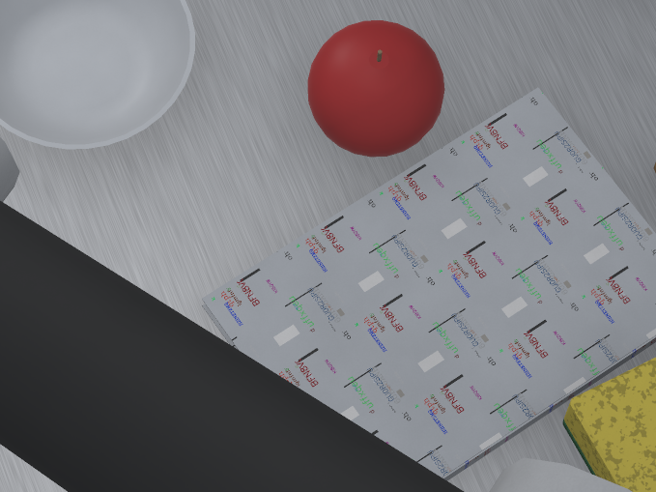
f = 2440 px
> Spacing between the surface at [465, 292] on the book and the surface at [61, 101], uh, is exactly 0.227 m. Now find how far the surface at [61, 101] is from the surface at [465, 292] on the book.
Straight line: 0.227 m.
